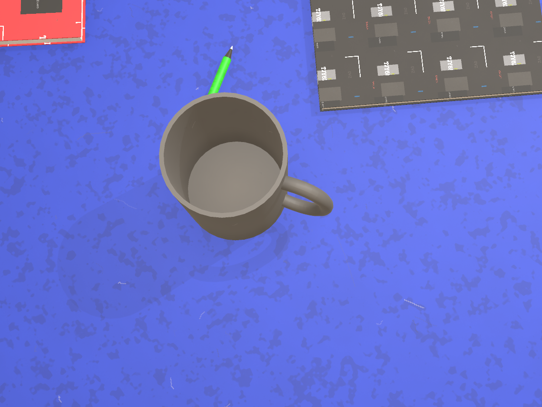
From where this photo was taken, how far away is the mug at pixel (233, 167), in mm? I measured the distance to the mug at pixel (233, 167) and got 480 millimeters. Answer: 480
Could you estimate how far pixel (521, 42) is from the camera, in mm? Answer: 487
